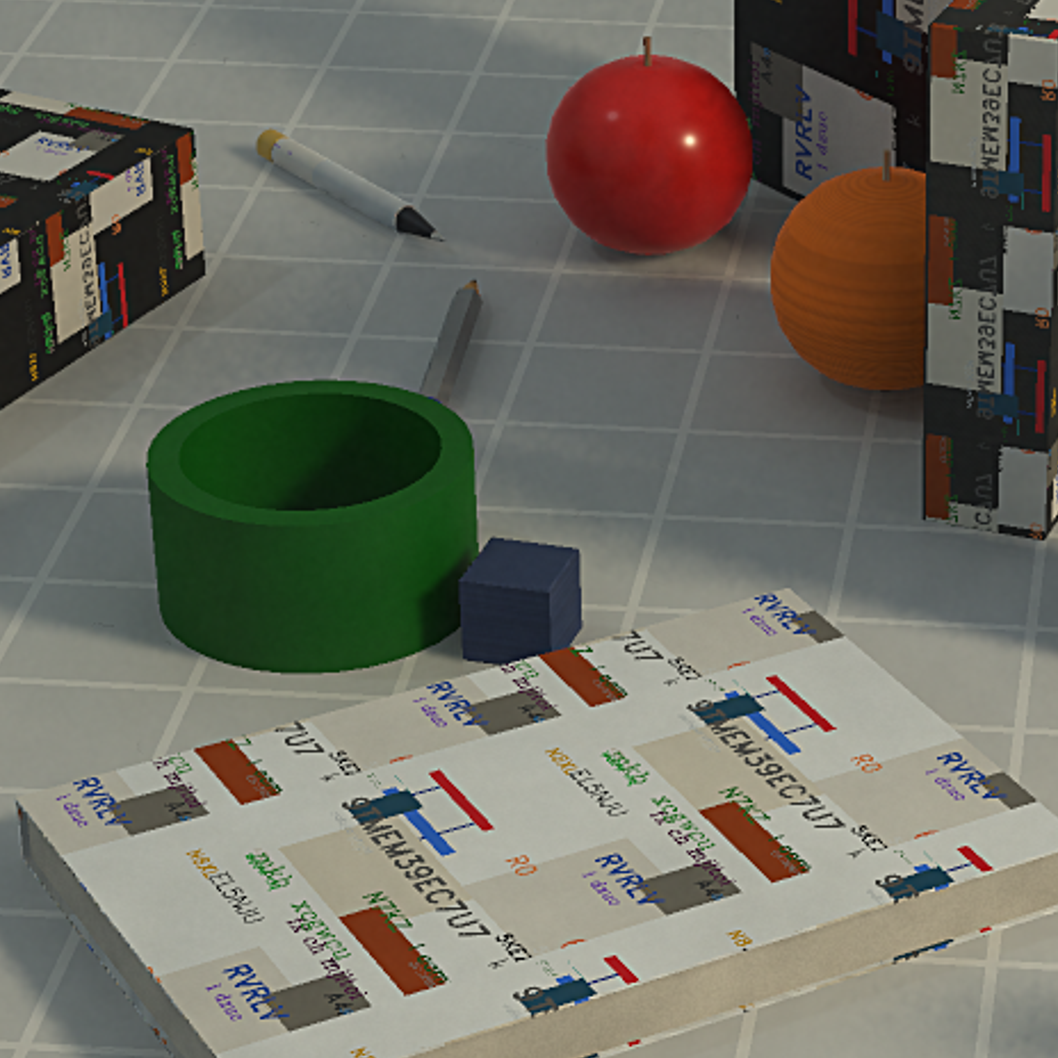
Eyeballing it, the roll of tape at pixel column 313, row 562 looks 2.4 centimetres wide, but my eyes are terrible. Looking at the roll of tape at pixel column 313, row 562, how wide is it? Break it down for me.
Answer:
Distance from the camera ≈ 119.9 cm
Edge pixels: (152, 536), (476, 518)
Span in the image = √((476 - 152)² + (536 - 518)²) = 324 px
Focal length ≈ 4160 px
Real span = distance from the camera × span in the image / focal length = 119.9 × 324 / 4160 = 9.3 cm
